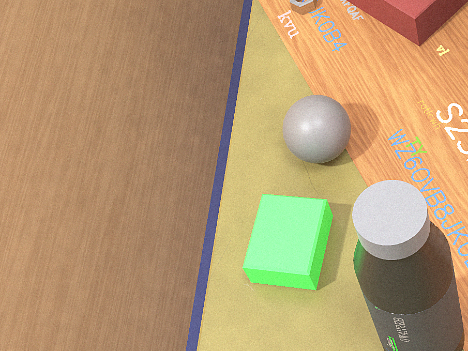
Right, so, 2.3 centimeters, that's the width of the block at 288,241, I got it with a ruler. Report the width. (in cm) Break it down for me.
True size = 2.3 cm (given)
So the width is 2.3 cm.
